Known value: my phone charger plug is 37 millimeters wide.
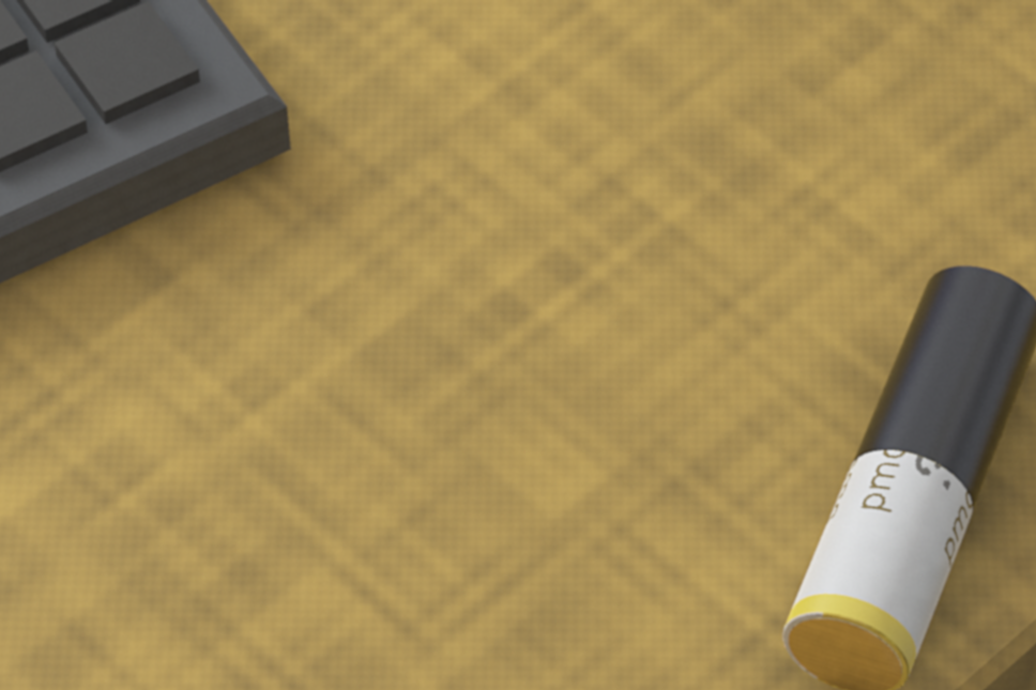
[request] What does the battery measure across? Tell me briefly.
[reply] Roughly 18 millimeters.
